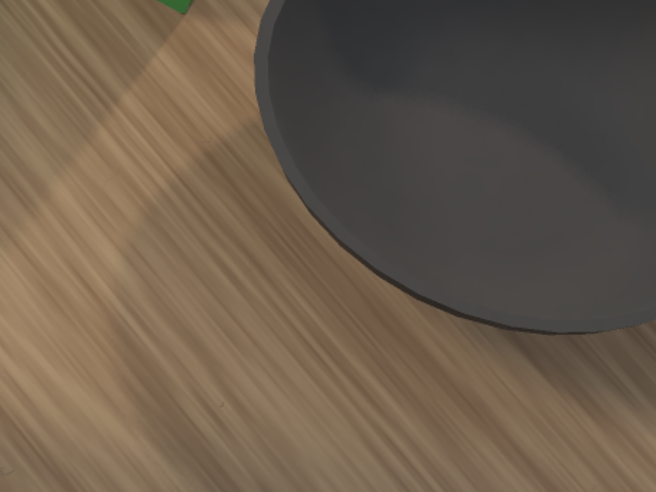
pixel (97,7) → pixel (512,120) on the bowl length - 0.094 meters
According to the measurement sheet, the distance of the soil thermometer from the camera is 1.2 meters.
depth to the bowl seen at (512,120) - 0.794 meters
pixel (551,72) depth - 0.804 meters
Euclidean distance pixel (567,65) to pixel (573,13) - 0.012 meters
